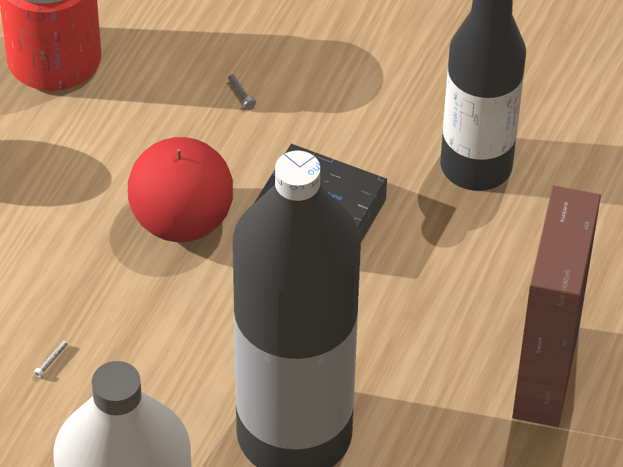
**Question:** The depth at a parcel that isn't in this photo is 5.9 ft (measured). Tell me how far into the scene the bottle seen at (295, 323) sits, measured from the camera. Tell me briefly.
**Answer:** The camera is 5.6 ft from the bottle seen at (295, 323).

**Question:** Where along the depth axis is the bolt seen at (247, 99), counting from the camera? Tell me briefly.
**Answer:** The bolt seen at (247, 99) sits about 6.9 ft away.

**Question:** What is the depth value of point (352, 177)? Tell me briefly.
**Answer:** I'd say 6.6 ft.

